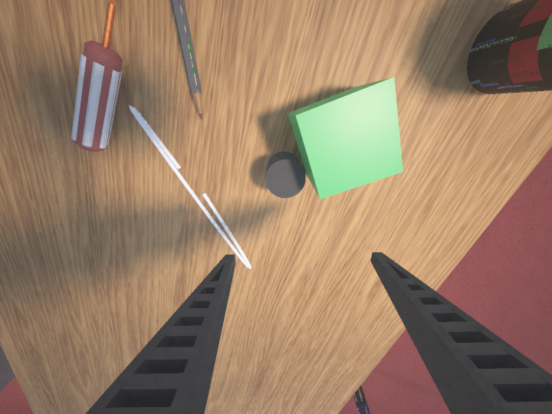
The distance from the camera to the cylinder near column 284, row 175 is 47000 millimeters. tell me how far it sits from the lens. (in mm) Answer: 47000 millimeters can't be right. It looks like about 155 millimeters.
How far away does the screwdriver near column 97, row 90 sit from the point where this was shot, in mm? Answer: Looks like 137 millimeters.
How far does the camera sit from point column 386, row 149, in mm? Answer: That's 125 millimeters.
